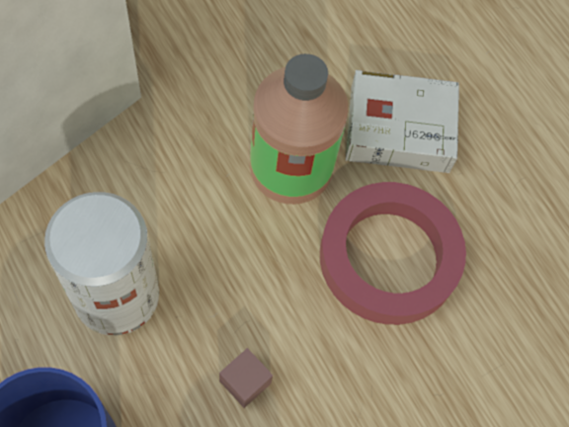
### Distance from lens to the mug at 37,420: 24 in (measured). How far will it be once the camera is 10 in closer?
14 in.

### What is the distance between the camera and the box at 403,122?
27.7 in.

